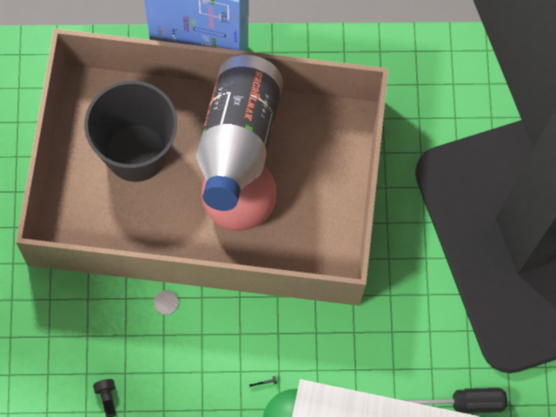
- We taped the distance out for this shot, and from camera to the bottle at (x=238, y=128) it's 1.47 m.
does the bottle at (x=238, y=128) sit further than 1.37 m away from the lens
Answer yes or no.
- yes
